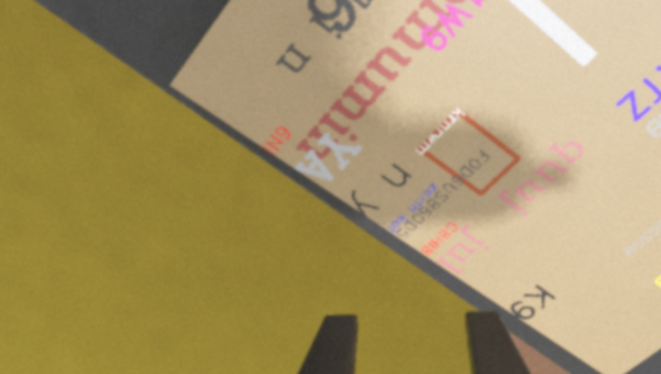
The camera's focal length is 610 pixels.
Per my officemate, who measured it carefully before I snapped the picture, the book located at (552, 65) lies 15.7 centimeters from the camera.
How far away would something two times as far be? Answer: 31.4 centimeters
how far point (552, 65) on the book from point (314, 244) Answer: about 58.5 centimeters
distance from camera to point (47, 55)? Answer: about 65.3 centimeters
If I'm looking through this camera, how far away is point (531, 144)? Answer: about 17 centimeters
